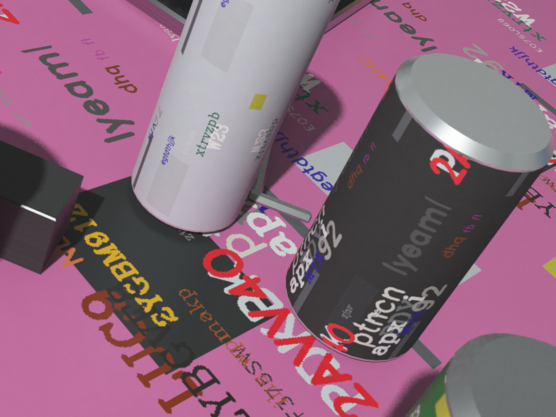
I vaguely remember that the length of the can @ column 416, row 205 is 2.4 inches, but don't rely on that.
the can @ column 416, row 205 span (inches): 5.2
